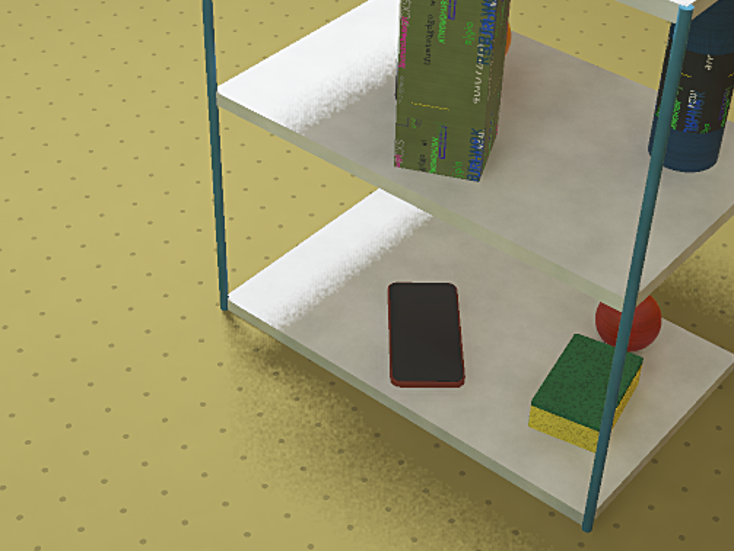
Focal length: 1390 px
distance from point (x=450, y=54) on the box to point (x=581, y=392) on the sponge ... 36 centimeters
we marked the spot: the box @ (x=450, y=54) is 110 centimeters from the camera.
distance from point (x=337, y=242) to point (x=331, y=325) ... 13 centimeters
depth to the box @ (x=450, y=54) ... 110 centimeters
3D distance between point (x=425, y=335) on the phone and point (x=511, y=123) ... 25 centimeters
